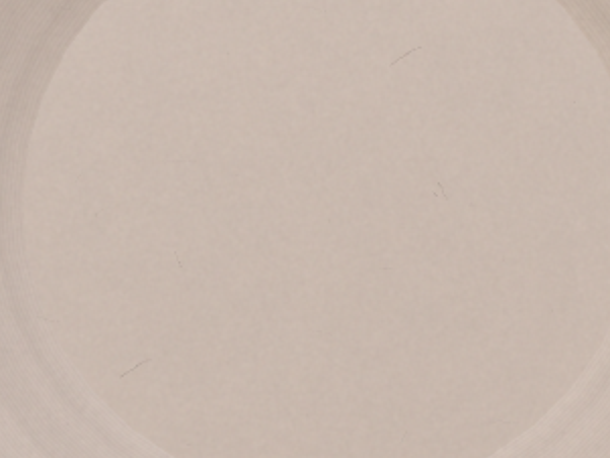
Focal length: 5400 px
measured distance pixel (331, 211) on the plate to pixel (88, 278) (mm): 46
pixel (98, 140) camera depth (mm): 986
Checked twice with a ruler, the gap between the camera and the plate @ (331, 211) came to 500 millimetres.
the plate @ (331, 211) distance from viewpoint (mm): 500
